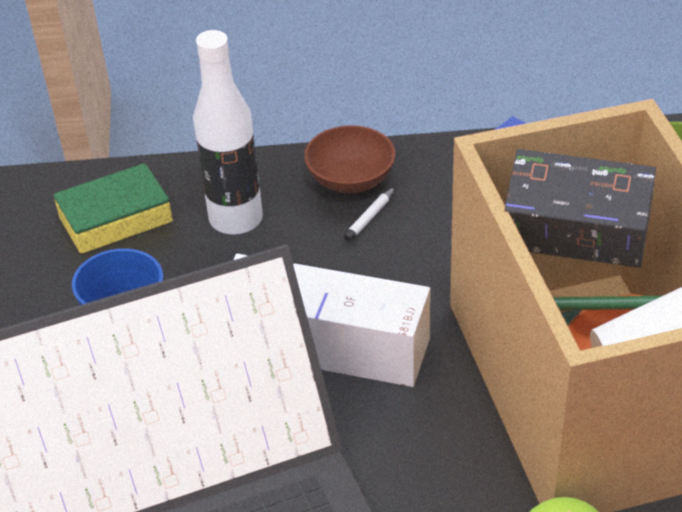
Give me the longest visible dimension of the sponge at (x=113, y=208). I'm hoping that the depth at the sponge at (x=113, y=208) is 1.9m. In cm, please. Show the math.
Depth ≈ 150.1 cm
Edge pixels: (64, 224), (162, 190)
Size in the image = √((162 − 64)² + (224 − 190)²) = 104 px
Focal length ≈ 1380 px
Real size = depth × size in the image ÷ focal length = 150.1 × 104 ÷ 1380 = 11.3 cm
